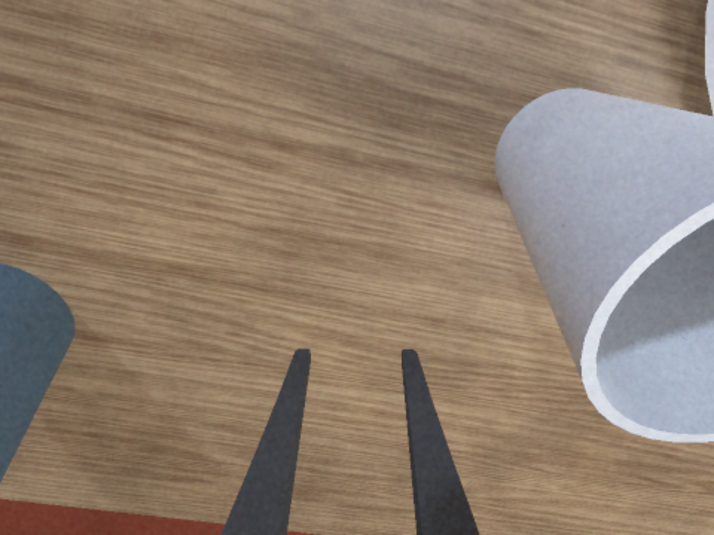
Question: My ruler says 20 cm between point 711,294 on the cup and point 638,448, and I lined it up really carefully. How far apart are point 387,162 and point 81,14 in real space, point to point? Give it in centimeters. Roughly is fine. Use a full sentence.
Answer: The vector from point 387,162 to point 81,14 has a length of 12 cm.

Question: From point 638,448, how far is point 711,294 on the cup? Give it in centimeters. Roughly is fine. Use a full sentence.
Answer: As the crow flies, point 711,294 on the cup to point 638,448 is 20 cm.

